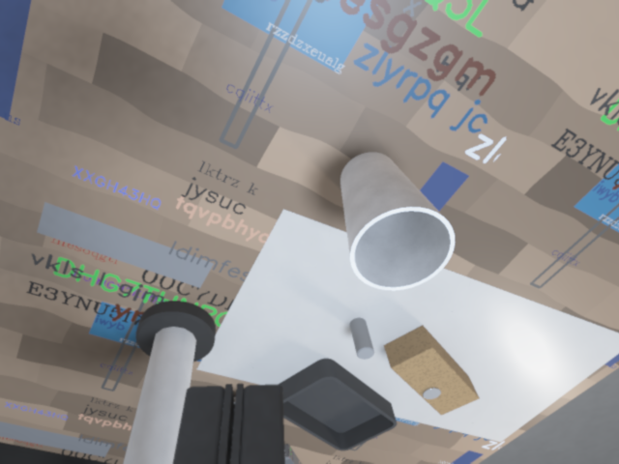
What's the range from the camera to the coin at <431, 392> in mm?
approx. 558 mm
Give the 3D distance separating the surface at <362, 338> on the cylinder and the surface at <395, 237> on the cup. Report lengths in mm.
approx. 164 mm
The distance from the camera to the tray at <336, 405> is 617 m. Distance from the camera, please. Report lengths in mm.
It looks closer to 617 mm, so I'd double-check that 617 m.
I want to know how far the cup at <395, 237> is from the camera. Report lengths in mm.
approx. 380 mm
